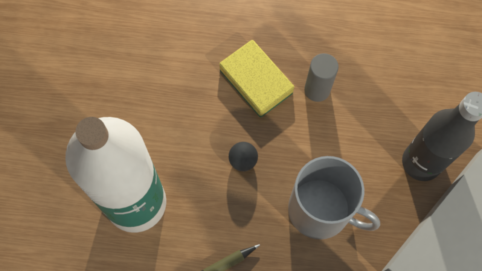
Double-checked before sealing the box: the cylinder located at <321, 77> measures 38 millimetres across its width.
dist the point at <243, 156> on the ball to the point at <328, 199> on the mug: 138 millimetres.
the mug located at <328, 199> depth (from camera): 937 millimetres.
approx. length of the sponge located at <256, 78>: 103 millimetres.
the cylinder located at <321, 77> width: 38 millimetres.
